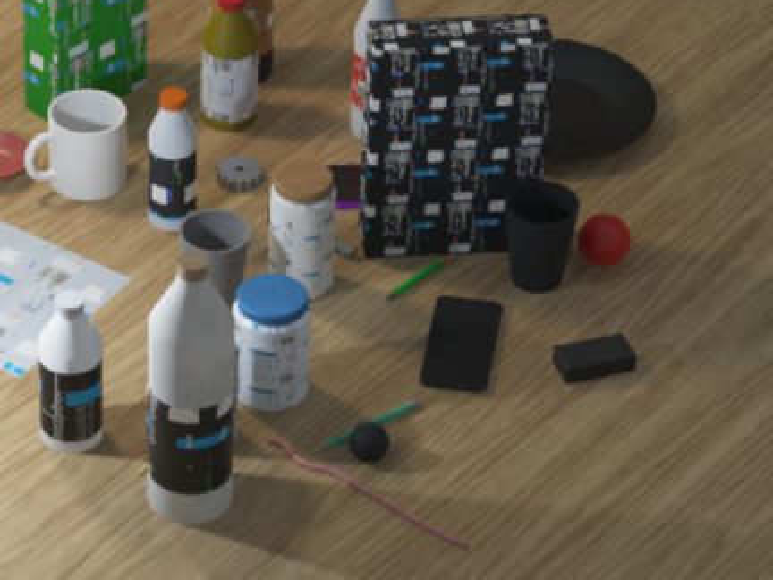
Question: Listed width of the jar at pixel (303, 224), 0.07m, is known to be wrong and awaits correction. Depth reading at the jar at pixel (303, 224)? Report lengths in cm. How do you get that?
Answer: True size ≈ 6.9 cm
Edges: (271, 228), (334, 230)
Size in the image = √((334 − 271)² + (230 − 228)²) = 63 px
Focal length ≈ 3920 px
Depth = focal length × true size / size in the image = 3920 × 6.9 / 63 = 429.3 cm
